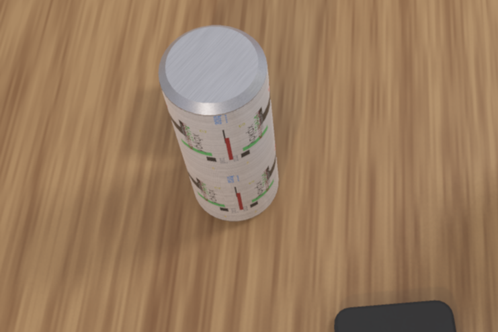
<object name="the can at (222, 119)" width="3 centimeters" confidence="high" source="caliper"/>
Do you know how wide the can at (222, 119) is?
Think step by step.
True span ≈ 3.0 cm (as stated)
There's nothing to calculate: the width is 3.0 cm.
